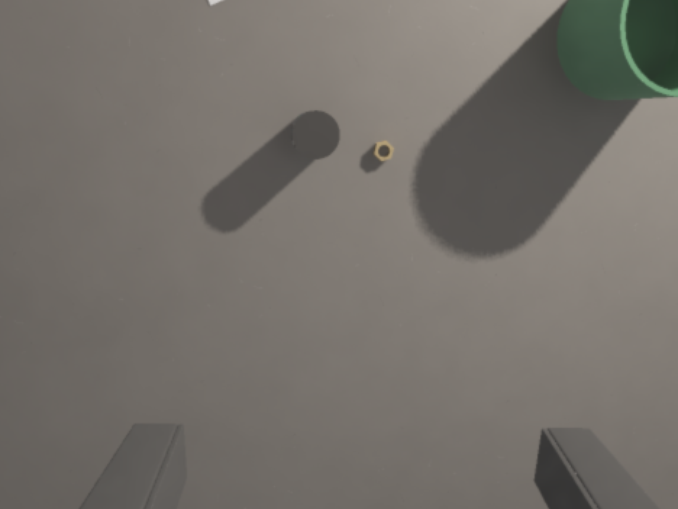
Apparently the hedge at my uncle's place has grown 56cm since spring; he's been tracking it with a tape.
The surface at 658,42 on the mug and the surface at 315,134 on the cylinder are 25.9cm apart.
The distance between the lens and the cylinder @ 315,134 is 37.5cm.
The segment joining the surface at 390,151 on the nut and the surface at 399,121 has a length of 2.3cm.
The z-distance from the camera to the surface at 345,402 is 46.3cm.
